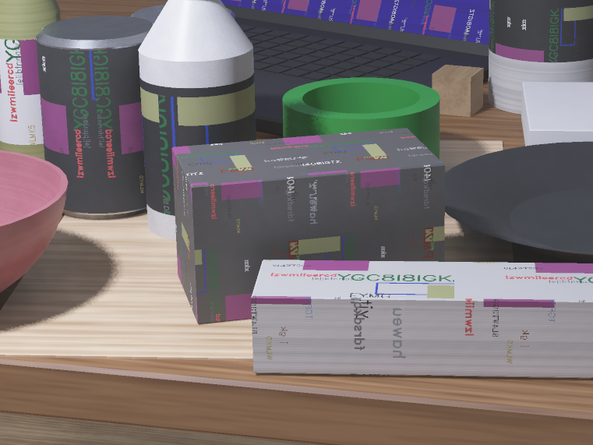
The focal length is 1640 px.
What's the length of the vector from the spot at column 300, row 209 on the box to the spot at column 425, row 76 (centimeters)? roughly 44.2 cm
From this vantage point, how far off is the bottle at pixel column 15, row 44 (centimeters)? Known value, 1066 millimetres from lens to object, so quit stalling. 106.6 cm
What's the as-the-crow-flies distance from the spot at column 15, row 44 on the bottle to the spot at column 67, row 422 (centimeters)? roughly 135.9 cm
